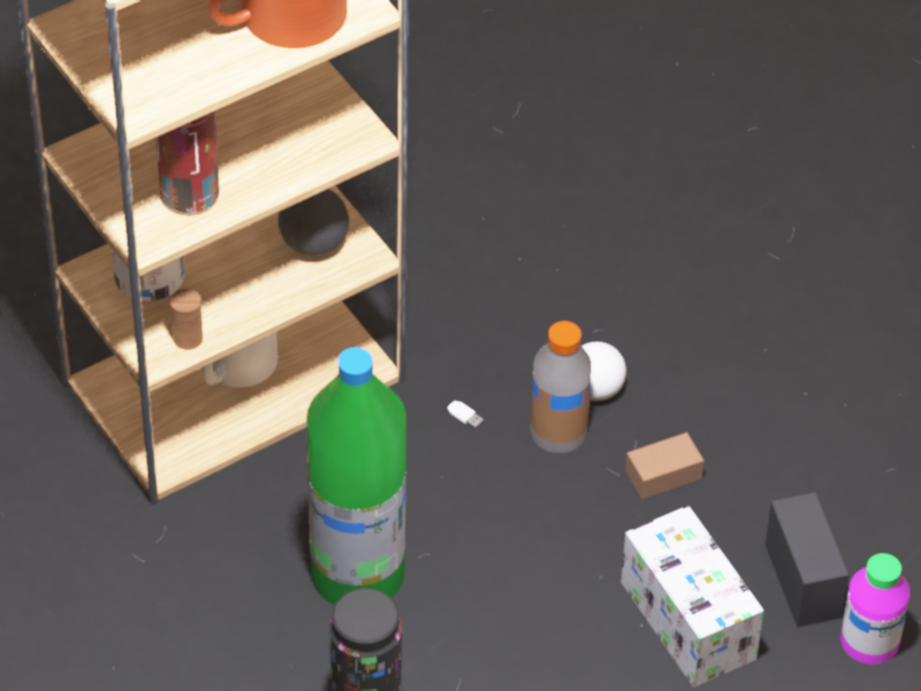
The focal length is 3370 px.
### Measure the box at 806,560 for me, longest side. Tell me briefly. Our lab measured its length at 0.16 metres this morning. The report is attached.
That's given as 0.16 metres.

